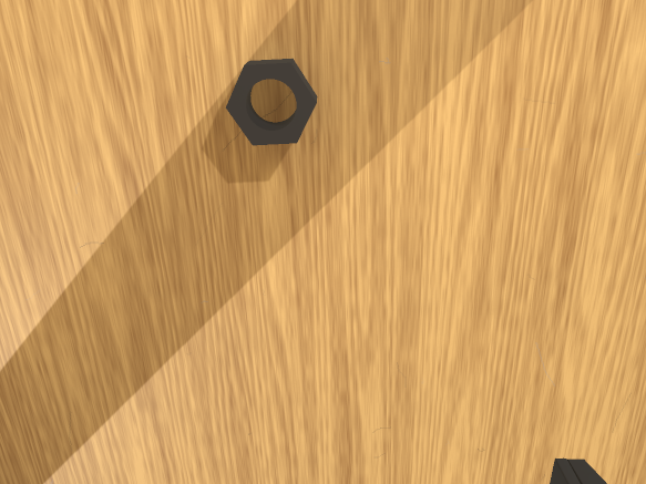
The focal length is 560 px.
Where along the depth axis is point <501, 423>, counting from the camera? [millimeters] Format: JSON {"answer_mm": 316}
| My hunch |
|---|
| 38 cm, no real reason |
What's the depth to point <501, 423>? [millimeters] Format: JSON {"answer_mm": 316}
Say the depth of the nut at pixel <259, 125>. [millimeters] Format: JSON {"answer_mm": 235}
